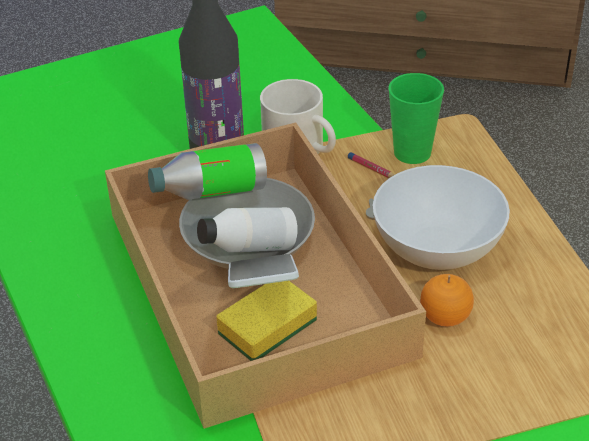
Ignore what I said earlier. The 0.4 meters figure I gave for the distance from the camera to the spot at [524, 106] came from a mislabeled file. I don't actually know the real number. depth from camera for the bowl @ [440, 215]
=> I'd say 1.45 meters.
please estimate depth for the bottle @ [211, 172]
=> It's about 1.38 meters away.
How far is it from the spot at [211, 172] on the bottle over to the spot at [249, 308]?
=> Looks like 0.19 meters.
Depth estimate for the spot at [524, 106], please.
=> 3.02 meters, roughly.
